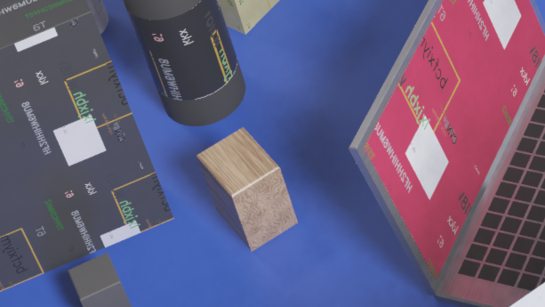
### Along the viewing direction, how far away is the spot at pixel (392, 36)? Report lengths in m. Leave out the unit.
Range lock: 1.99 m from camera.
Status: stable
1.99

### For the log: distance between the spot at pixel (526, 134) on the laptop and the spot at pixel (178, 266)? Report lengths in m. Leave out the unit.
0.36

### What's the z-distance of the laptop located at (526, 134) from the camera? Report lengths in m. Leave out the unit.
1.85

